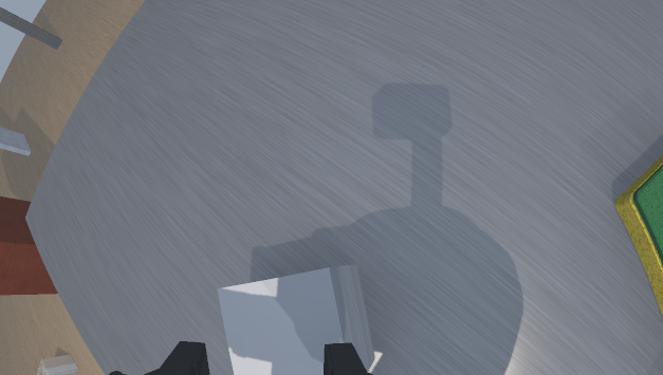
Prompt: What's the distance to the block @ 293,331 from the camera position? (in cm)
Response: Roughly 12.5 cm from the viewpoint.

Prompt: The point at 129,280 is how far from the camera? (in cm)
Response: Its depth is about 21.6 cm.

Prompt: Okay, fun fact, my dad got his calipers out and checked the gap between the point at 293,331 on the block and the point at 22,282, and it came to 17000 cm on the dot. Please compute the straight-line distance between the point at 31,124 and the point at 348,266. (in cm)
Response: About 290.4 cm, straight-line.

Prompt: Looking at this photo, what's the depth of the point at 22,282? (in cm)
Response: 76.5 cm from the camera.

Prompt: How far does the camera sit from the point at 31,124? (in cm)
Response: Roughly 187.5 cm from the viewpoint.

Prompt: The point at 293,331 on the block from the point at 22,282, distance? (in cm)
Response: That 17000 cm doesn't fit this picture. I'd estimate 120.2 cm.

